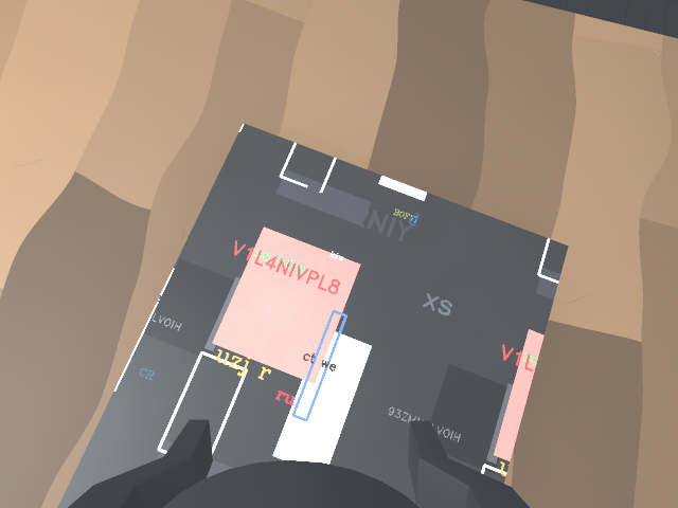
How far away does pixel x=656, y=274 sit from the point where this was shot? Close to 8.3 inches.
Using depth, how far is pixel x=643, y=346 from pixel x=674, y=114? 4.8 inches or so.
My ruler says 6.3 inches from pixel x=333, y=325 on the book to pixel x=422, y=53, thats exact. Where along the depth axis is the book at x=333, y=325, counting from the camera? The camera is 7.6 inches from the book at x=333, y=325.
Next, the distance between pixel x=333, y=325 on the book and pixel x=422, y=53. From what you told me, 6.3 inches.
